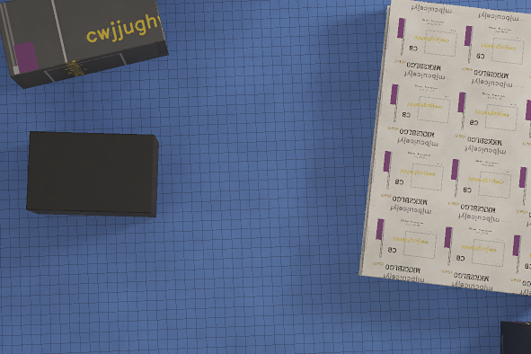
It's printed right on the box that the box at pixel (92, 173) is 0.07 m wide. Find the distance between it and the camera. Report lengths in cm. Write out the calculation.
True size ≈ 7.0 cm (from the question)
Edge pixels: (91, 215), (93, 133)
Size in the image = √((93 - 91)² + (215 - 133)²) = 82 px
Focal length ≈ 1470 px
Depth = focal length × true size / size in the image = 1470 × 7.0 / 82 = 125.5 cm
